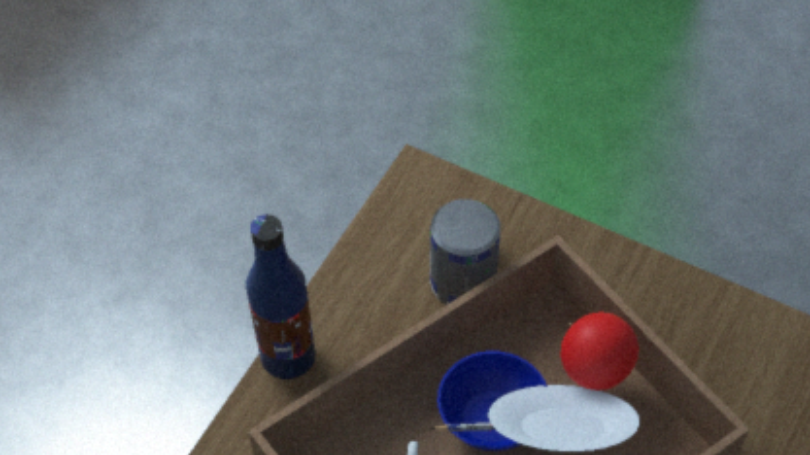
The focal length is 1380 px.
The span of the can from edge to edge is 7 cm.
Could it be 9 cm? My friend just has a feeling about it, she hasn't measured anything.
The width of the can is 7 cm.
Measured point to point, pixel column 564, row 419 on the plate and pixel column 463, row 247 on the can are 21 cm apart.
